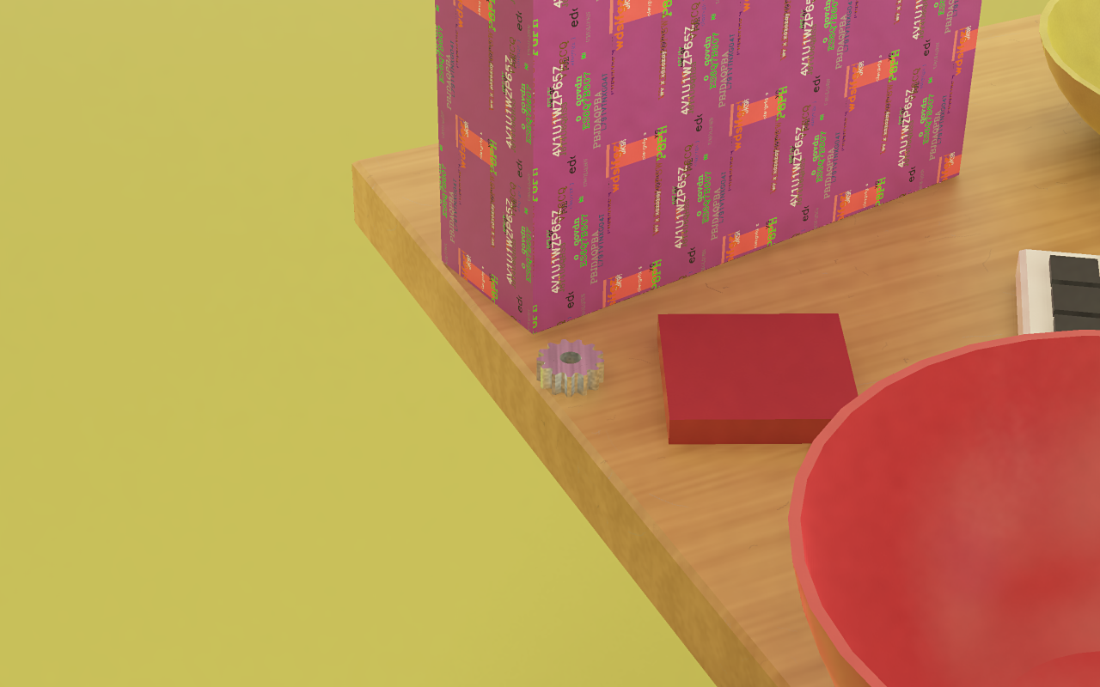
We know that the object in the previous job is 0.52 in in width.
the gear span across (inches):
0.8
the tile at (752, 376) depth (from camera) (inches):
26.3
